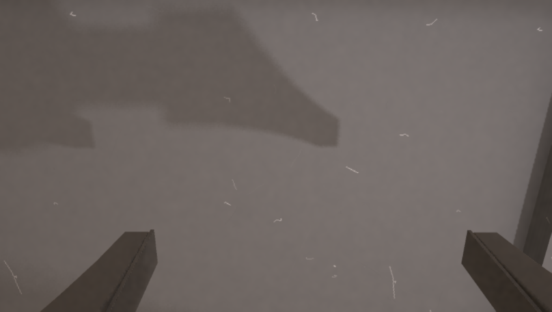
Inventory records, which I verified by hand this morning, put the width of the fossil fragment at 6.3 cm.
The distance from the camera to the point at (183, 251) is 18.4 cm.
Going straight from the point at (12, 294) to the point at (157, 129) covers 10.7 cm.
